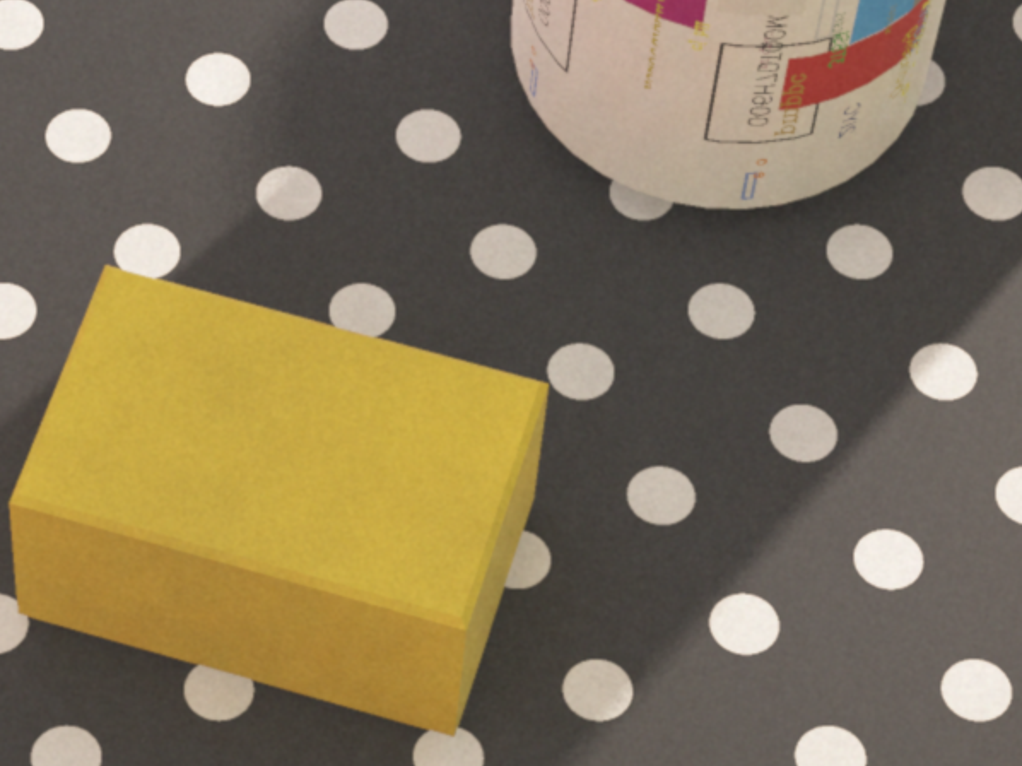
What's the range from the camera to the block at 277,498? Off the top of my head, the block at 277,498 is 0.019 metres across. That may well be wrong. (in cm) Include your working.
Actual span ~ 6.9 cm
Edge pixels: (40, 430), (511, 563)
Span in the image = sqrt((511 - 40)**2 + (563 - 430)**2) = 489 px
Focal length ~ 4130 px
Depth = focal length * actual span / span in the image = 4130 * 6.9 / 489 = 58.3 cm
